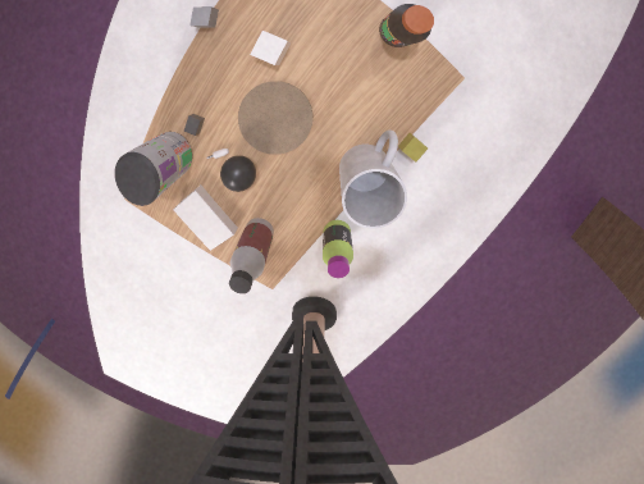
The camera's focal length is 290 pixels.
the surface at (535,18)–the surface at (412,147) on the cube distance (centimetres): 30.2
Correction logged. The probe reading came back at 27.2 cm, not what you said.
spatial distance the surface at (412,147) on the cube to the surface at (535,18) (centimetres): 27.2
